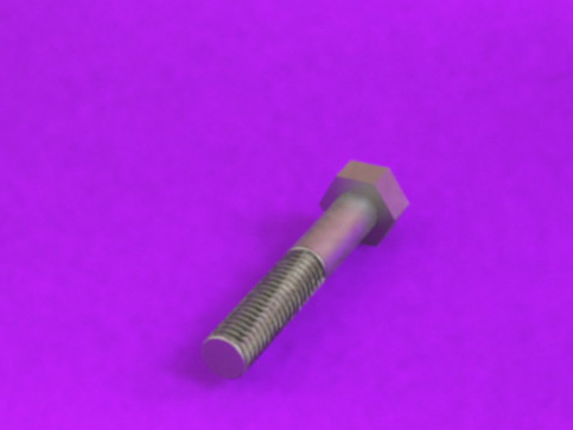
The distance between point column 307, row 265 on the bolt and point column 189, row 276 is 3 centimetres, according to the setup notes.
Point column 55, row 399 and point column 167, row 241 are 5.5 centimetres apart.
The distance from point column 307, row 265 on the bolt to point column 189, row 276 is 3 centimetres.
